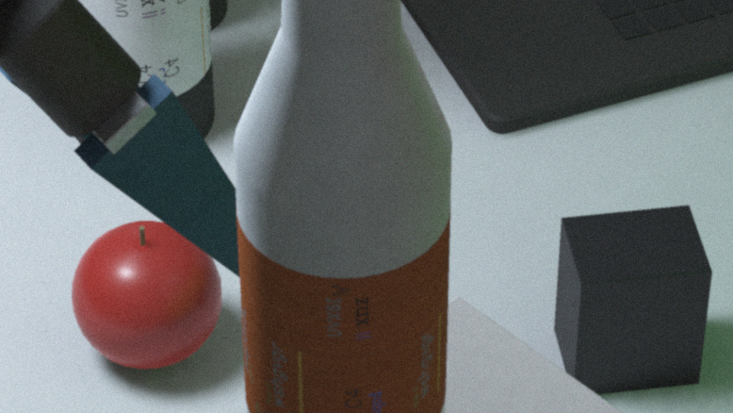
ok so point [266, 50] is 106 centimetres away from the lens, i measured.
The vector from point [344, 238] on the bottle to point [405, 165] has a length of 2 centimetres.
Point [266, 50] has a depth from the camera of 106 centimetres.
